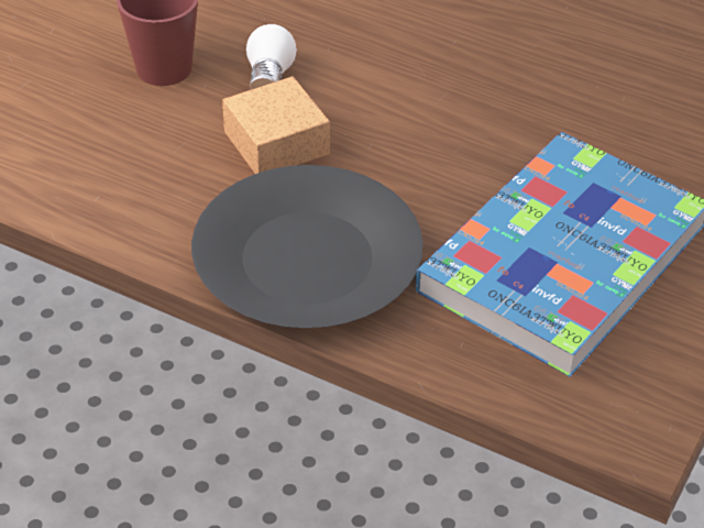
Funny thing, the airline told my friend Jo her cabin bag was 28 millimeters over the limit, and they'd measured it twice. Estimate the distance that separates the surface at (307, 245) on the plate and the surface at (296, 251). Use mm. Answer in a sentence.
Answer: The Euclidean distance from the surface at (307, 245) on the plate to the surface at (296, 251) measures 10 millimeters.
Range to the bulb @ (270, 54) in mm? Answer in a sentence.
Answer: The bulb @ (270, 54) has a depth from the camera of 1345 millimeters.
